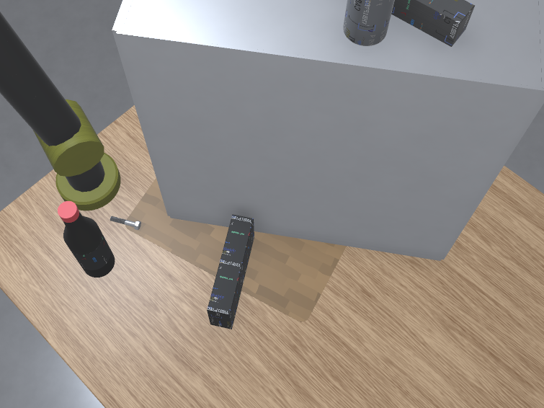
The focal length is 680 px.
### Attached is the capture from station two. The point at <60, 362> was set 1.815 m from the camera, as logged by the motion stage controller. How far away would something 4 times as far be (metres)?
7.26

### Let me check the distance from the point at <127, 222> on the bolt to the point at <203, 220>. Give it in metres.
0.128

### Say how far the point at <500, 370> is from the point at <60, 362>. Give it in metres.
1.198

